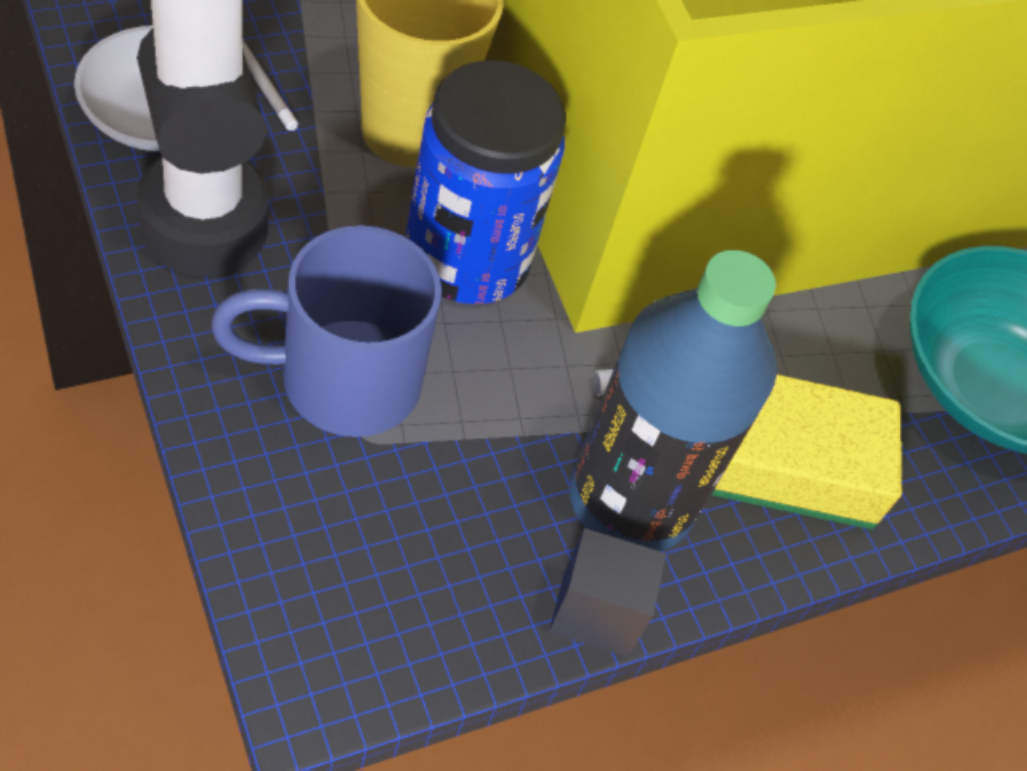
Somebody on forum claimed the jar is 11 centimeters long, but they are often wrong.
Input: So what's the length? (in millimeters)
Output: 134
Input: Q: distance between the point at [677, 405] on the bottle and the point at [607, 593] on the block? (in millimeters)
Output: 100
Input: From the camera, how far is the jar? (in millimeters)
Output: 695
